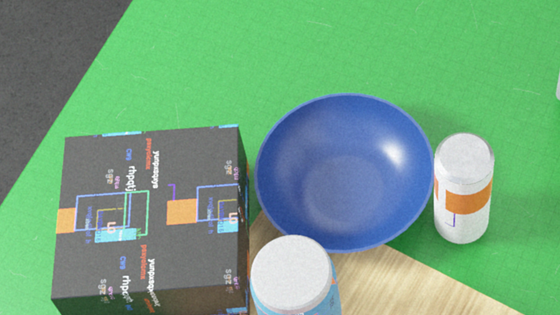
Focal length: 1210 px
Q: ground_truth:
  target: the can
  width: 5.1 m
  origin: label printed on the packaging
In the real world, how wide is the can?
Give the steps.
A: 5.1 m can't be right, so I'll go by the picture.
Depth ~ 108.8 cm
Endpoints: (434, 186), (490, 189)
Apparent span = sqrt((490 - 434)**2 + (189 - 186)**2) = 56 px
True span = depth * apparent span / focal length = 108.8 * 56 / 1210 = 5.0 cm
